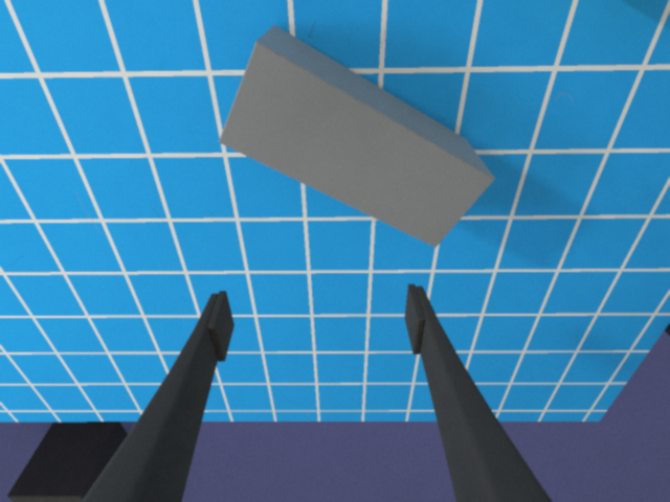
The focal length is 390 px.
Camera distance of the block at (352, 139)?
Around 152 millimeters.
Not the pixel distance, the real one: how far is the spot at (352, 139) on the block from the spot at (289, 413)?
Around 279 millimeters.
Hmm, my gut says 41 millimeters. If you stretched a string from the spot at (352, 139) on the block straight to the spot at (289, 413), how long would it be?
Around 279 millimeters.
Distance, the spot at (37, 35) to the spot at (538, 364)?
Around 372 millimeters.
